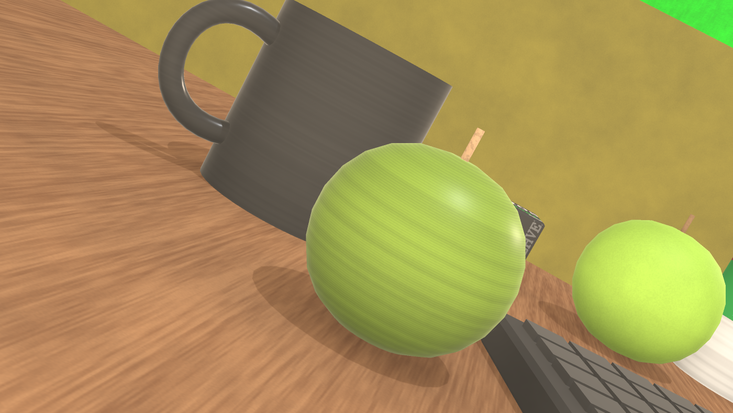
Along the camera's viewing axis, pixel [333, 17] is 0.92 m out.
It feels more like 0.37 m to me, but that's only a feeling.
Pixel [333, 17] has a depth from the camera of 0.92 m.
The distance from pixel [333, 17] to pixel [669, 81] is 0.34 m.
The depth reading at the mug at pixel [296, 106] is 0.34 m.
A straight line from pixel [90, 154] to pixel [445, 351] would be 0.14 m long.
